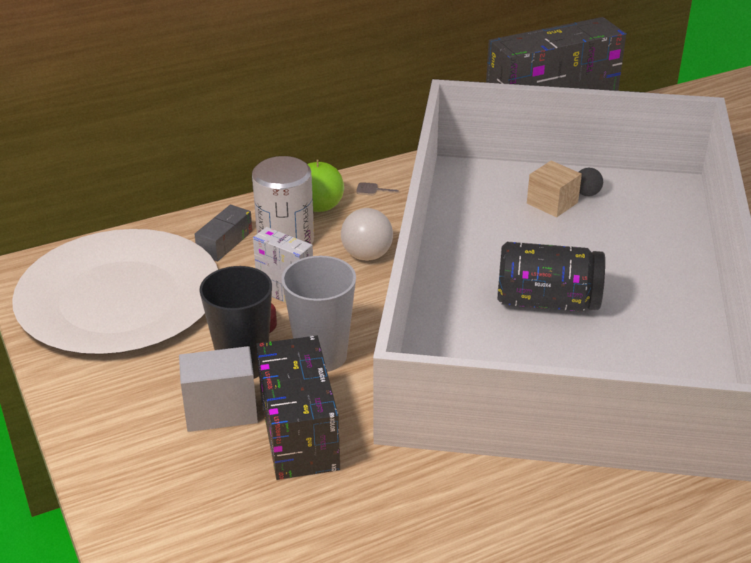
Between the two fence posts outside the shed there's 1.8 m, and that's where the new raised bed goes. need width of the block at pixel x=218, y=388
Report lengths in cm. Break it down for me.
Depth ≈ 117.7 cm
Edge pixels: (182, 393), (253, 384)
Size in the image = sqrt((253 - 182)^2 + (393 - 384)^2) = 72 px
Focal length ≈ 1130 px
Real size = depth * size in the image / focal length = 117.7 * 72 / 1130 = 7.5 cm
